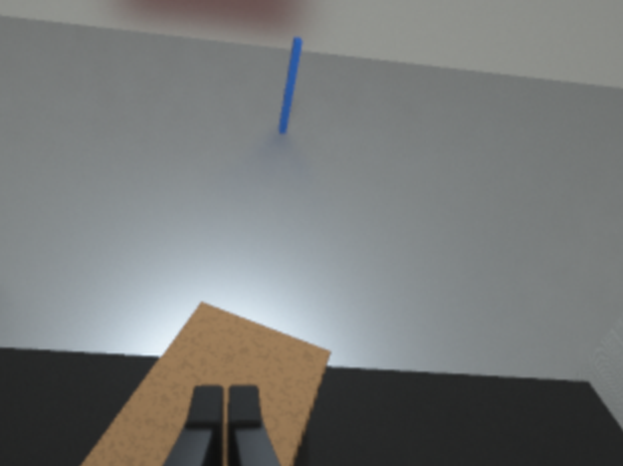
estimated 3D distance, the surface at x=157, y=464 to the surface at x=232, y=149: 2541 mm.
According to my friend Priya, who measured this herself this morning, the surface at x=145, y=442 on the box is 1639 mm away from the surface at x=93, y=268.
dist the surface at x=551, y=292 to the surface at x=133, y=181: 1852 mm.
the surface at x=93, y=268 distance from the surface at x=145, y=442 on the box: 1639 mm.
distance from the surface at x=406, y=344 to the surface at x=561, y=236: 1254 mm.
